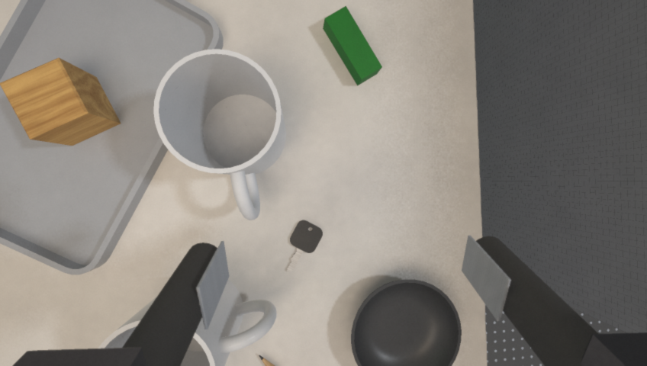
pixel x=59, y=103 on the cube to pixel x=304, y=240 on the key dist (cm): 22
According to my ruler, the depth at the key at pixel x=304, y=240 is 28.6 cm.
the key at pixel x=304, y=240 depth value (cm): 28.6
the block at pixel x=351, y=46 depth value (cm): 27.3
